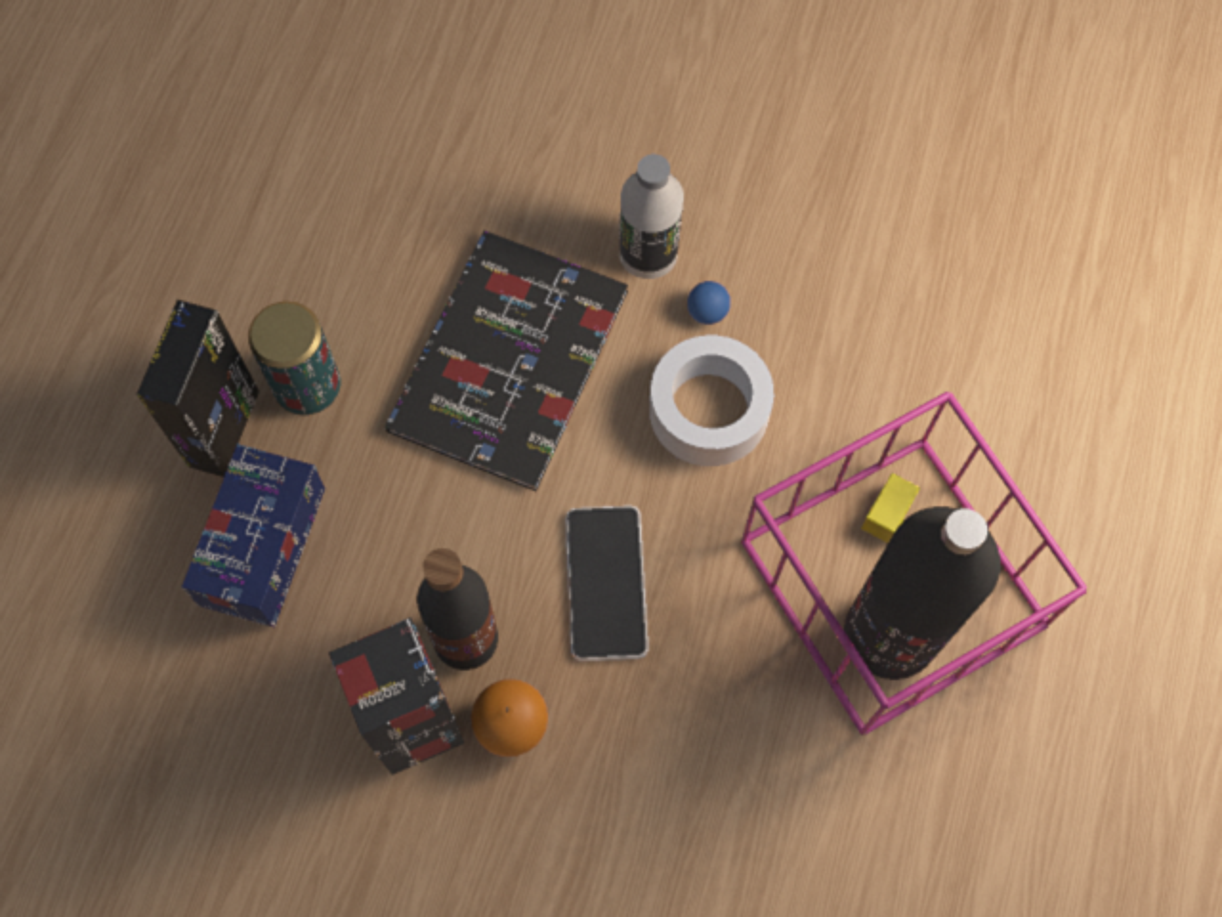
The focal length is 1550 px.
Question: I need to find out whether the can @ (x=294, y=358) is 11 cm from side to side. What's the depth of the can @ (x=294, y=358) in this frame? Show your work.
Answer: Actual size ~ 6.3 cm
Edge pixels: (264, 373), (328, 342)
Apparent size = sqrt((328 - 264)**2 + (373 - 342)**2) = 71 px
Distance = focal length * actual size / apparent size = 1550 * 6.3 / 71 = 137.5 cm
